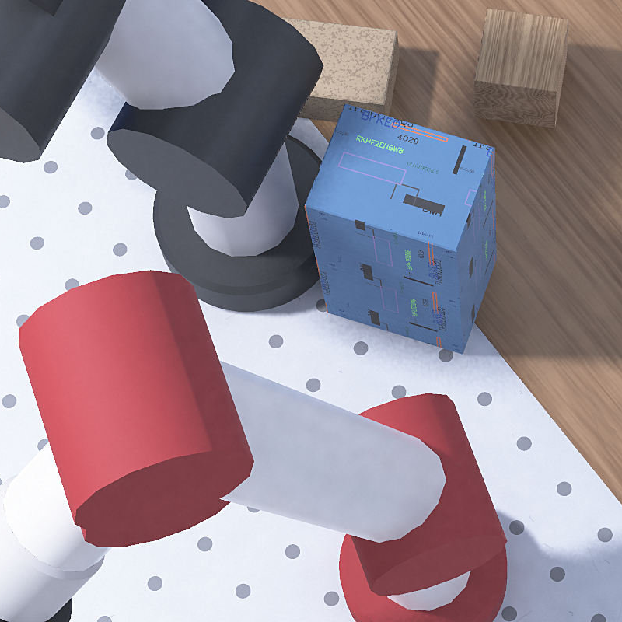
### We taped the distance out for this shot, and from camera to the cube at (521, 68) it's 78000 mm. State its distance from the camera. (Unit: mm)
That 78000 mm doesn't fit this picture. I'd estimate 1344 mm.

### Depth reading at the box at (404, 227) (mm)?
1185 mm.

